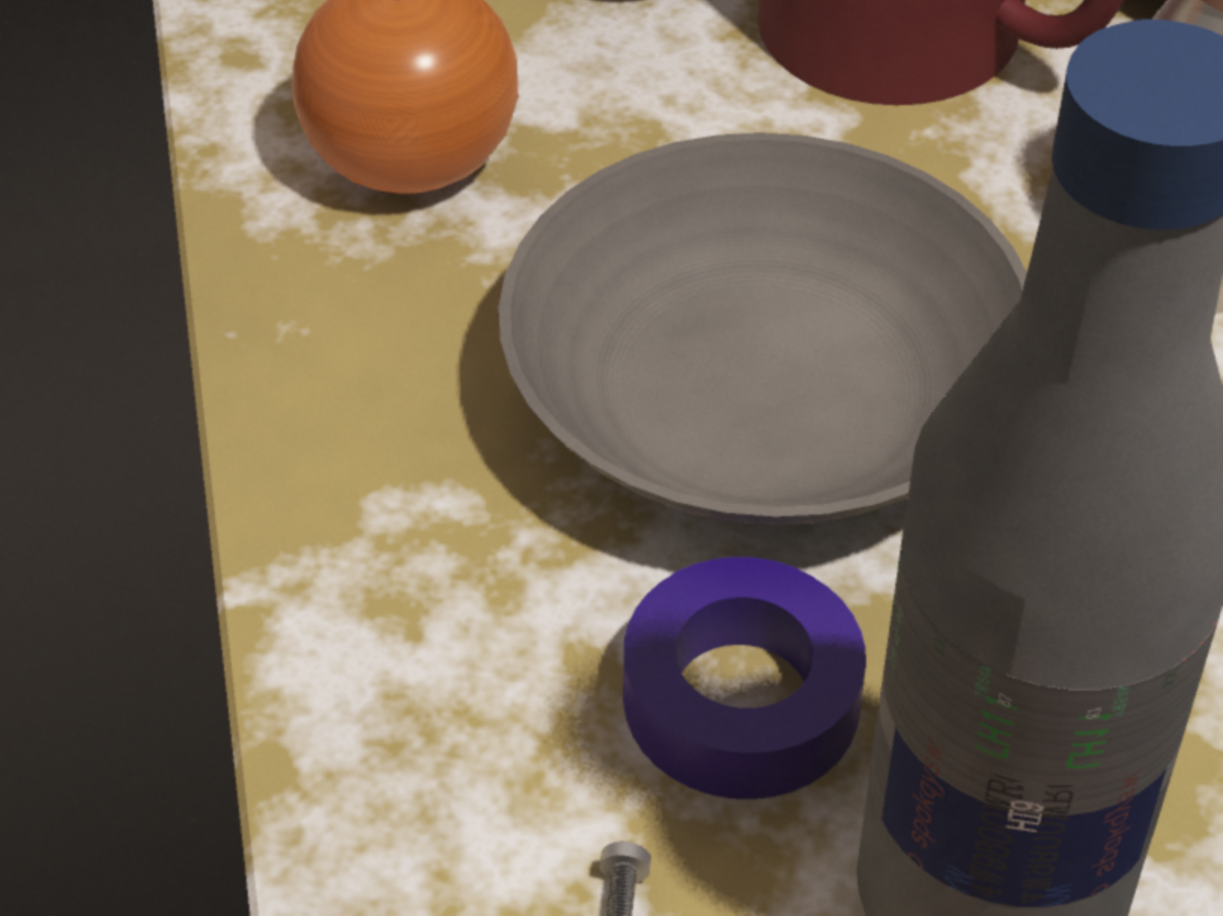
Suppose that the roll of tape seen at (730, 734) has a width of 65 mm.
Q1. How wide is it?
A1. 65 mm

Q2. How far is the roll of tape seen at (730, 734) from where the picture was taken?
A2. 626 mm

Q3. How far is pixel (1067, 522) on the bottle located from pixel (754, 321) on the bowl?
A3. 292 mm

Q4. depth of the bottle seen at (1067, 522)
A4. 469 mm

